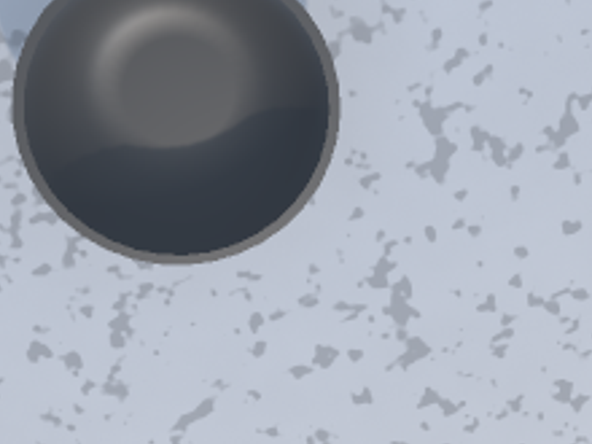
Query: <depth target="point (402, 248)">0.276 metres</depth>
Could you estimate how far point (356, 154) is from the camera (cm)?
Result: ~26.4 cm
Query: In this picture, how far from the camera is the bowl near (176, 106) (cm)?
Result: ~24.9 cm
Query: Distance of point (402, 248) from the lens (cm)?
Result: 27.6 cm
